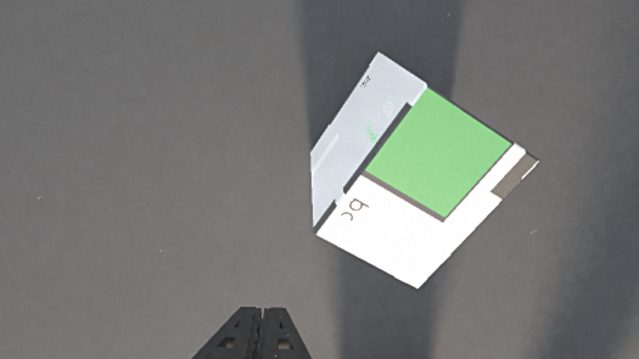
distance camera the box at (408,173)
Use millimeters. 128 mm
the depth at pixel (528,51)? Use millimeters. 194 mm
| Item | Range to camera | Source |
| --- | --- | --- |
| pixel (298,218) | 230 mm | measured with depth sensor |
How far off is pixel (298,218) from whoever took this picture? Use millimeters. 230 mm
